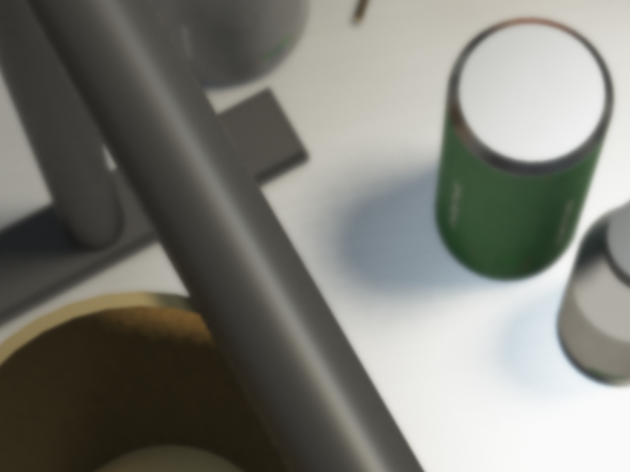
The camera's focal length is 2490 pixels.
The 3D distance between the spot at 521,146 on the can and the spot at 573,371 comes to 14.2 centimeters.
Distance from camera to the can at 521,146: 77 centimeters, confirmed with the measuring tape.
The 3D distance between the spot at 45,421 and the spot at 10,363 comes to 3.4 centimeters.
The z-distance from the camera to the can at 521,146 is 77 centimeters.
